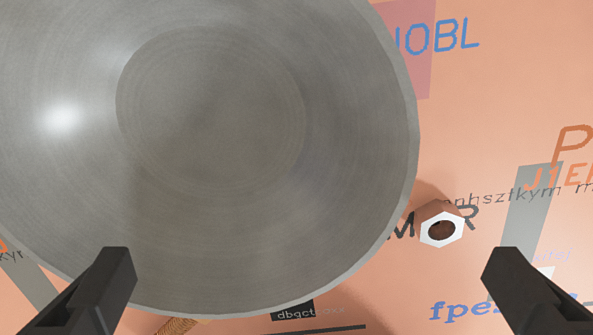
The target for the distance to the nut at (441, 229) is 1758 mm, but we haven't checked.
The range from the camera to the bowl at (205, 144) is 140 mm.
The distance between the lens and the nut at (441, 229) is 167 mm.
